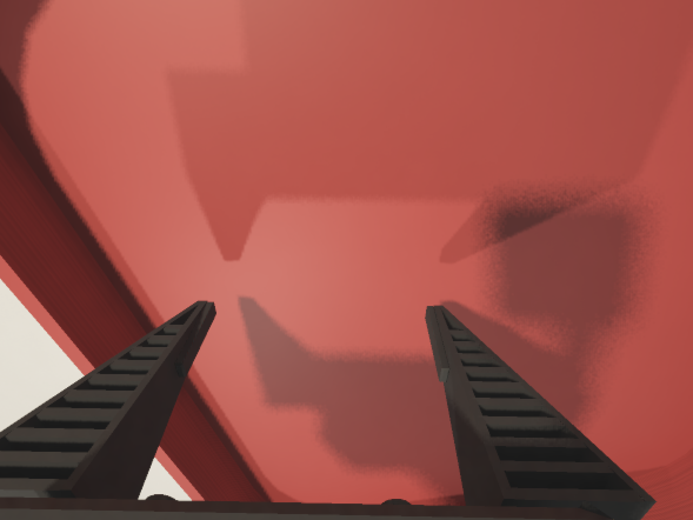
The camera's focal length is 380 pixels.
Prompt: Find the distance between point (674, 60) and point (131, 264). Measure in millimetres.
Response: 175

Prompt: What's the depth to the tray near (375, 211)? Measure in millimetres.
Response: 122

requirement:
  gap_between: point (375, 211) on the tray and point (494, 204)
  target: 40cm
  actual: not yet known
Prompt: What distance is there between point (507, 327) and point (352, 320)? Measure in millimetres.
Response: 60

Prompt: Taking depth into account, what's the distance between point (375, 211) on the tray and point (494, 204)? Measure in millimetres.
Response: 38

